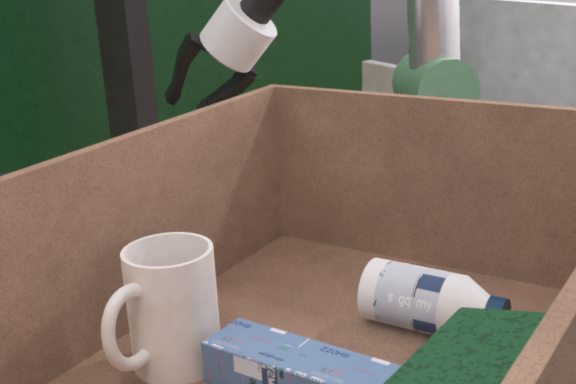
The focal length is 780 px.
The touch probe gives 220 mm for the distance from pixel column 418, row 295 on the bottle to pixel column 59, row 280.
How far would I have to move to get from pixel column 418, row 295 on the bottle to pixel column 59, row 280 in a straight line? 220 mm
